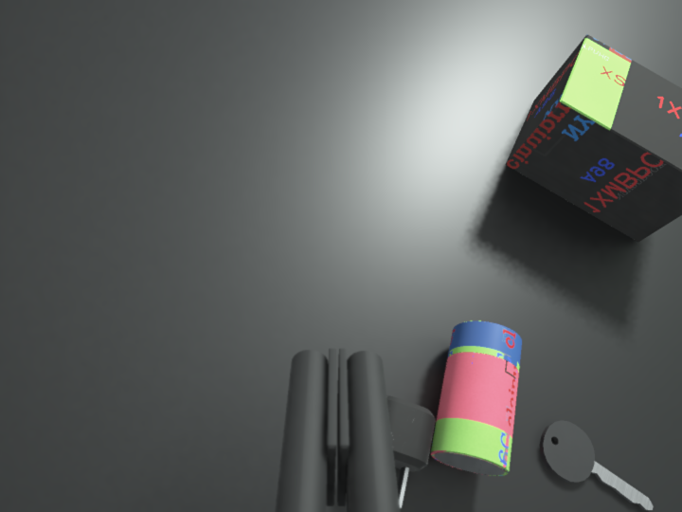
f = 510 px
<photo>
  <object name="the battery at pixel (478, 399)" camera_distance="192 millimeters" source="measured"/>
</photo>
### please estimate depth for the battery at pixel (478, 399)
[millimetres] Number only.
192

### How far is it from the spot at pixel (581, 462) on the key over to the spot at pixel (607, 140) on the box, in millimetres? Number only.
149

